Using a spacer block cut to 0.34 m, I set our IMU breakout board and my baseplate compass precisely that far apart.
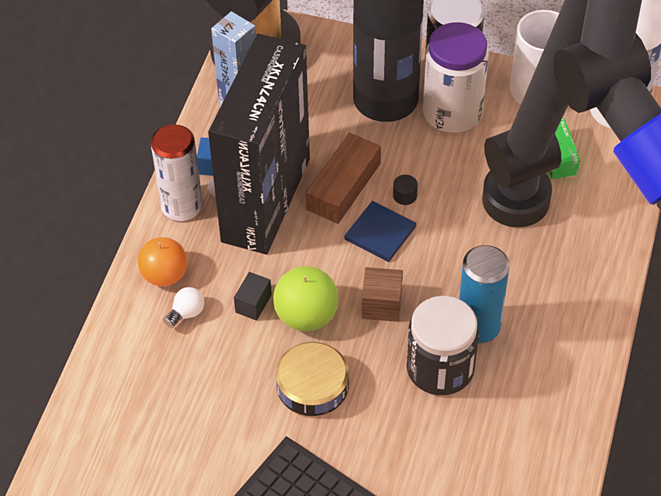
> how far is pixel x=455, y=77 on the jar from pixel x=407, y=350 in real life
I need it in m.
0.37
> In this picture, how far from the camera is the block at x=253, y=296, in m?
1.85
